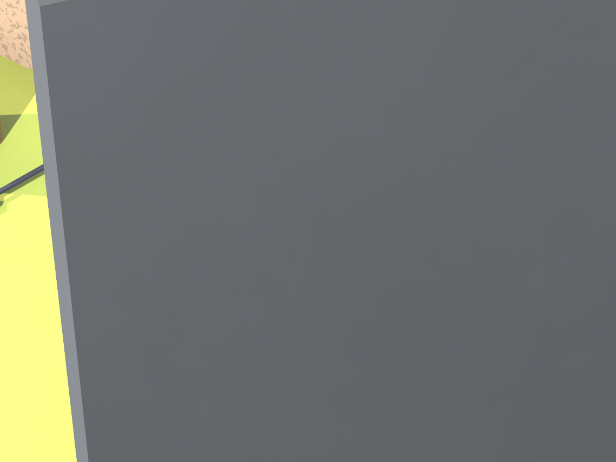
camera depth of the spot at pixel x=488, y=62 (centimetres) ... 73.6
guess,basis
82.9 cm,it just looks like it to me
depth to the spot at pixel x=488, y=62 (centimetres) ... 73.6
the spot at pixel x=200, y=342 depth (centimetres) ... 77.7
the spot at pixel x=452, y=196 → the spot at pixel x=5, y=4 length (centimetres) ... 68.1
